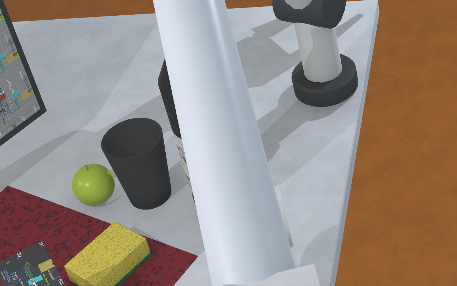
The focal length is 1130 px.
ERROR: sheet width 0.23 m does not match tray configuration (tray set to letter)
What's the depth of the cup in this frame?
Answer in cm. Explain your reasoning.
Actual size ≈ 7.9 cm
Opposite edges: (112, 168), (166, 159)
Apparent size = √((166 − 112)² + (168 − 159)²) = 55 px
Depth = focal length × actual size / apparent size = 1130 × 7.9 / 55 = 162.3 cm
